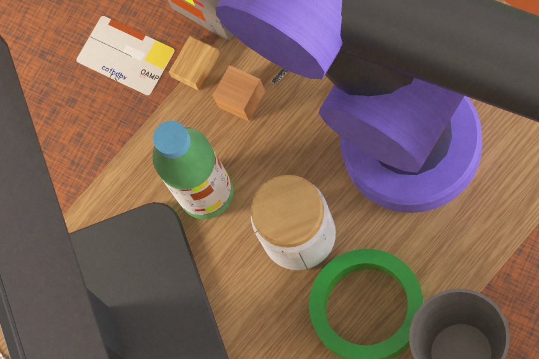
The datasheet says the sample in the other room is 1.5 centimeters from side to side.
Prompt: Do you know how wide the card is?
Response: 5 centimeters

